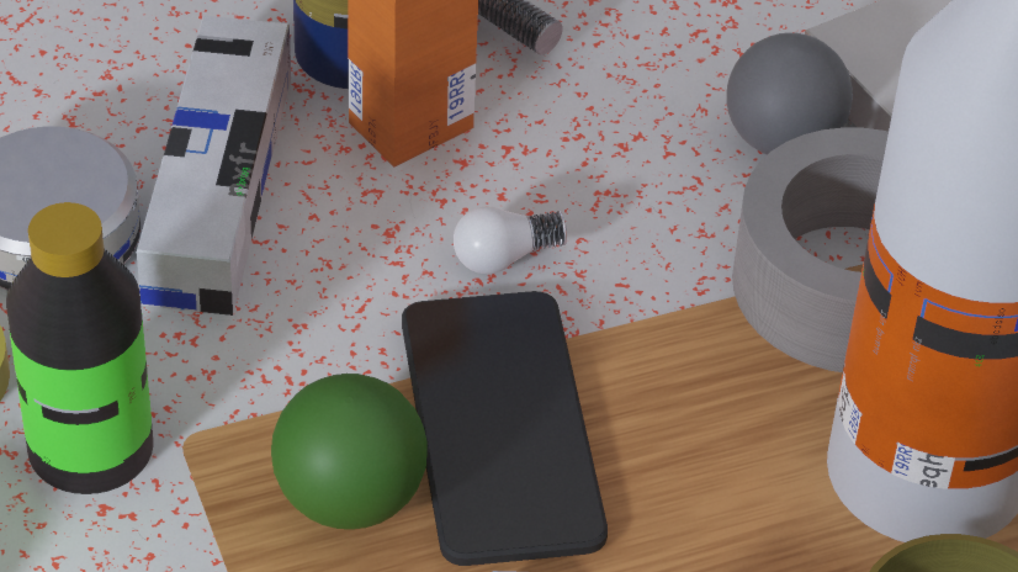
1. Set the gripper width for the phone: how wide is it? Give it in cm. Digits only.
7.1
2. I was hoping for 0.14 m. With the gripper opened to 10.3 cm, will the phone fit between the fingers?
Yes.
